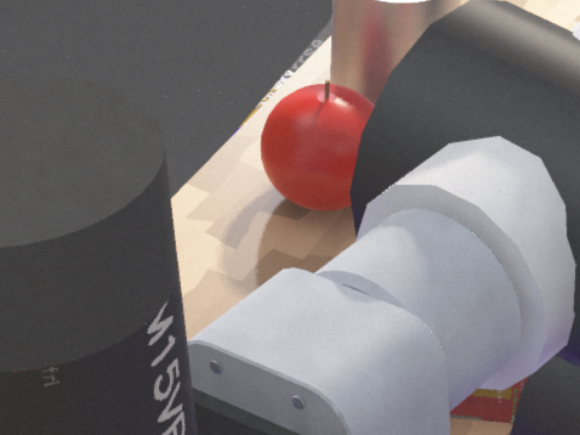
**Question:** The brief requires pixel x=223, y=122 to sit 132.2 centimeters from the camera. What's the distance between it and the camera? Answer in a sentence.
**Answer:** The camera is 300.1 centimeters from pixel x=223, y=122.

